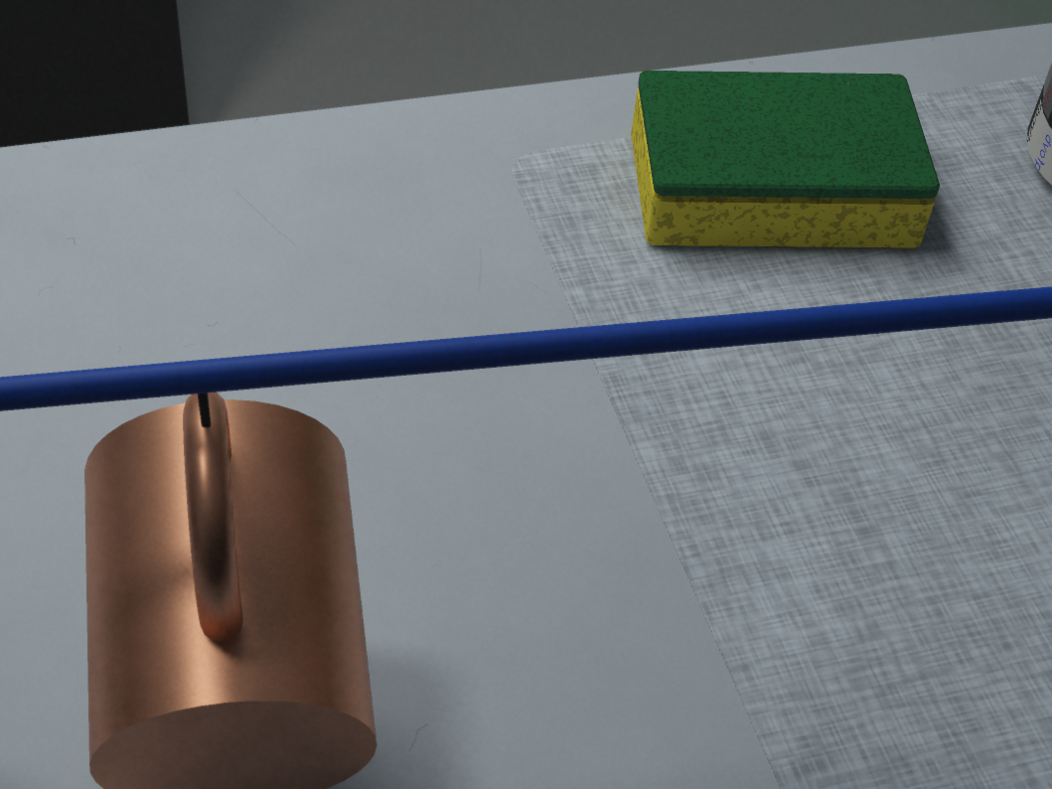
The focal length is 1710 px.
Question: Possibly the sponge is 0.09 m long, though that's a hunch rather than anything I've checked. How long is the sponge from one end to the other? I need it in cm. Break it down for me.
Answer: Distance ≈ 64.5 cm
Edge pixels: (634, 157), (931, 160)
Apparent span = sqrt((931 - 634)^2 + (160 - 157)^2) = 297 px
Real span = distance * apparent span / focal length = 64.5 * 297 / 1710 = 11.2 cm
